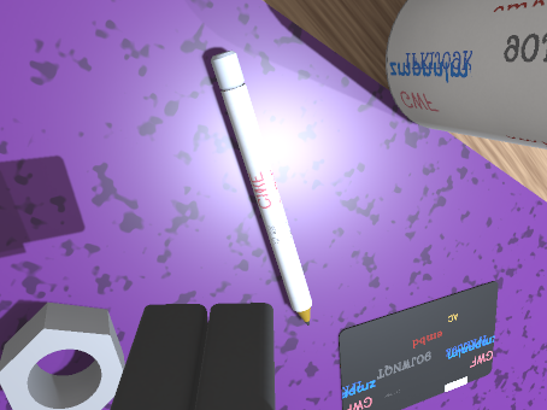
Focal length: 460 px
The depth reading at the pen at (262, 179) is 15.4 cm.
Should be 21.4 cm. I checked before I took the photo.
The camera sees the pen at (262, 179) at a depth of 21.4 cm.
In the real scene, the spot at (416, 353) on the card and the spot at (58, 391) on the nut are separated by 20.9 cm, point to point.
